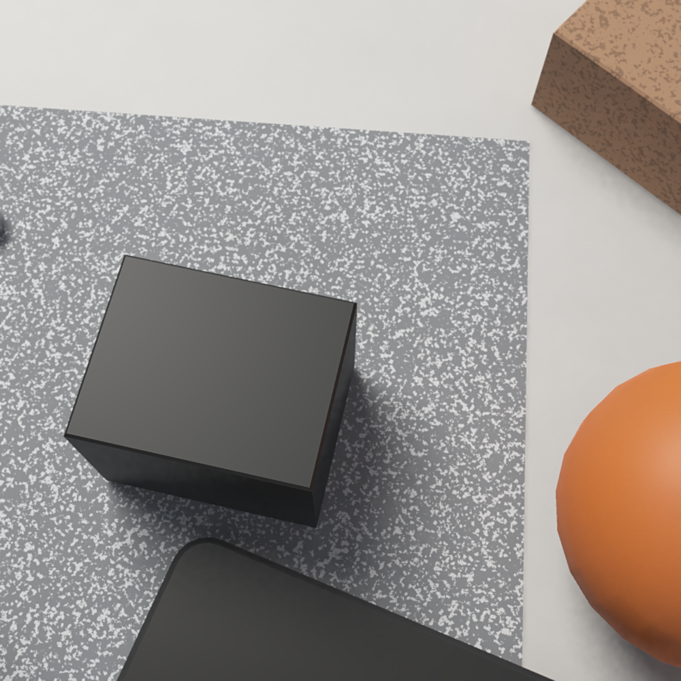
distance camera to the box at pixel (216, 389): 0.262 meters
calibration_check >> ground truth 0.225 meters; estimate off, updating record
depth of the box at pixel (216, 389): 0.225 meters
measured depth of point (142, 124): 0.302 meters
